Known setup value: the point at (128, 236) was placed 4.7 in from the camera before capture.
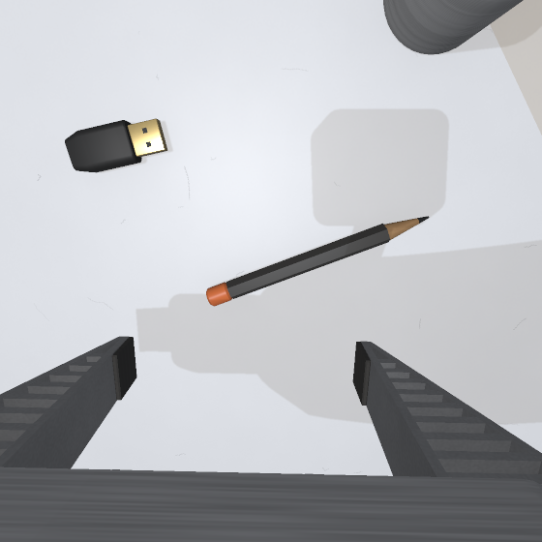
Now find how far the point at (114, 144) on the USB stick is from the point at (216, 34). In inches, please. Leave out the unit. 1.7
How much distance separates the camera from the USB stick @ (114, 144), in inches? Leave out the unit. 4.1
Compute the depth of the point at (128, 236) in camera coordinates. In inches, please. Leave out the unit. 4.7
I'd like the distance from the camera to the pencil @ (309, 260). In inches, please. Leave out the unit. 4.5
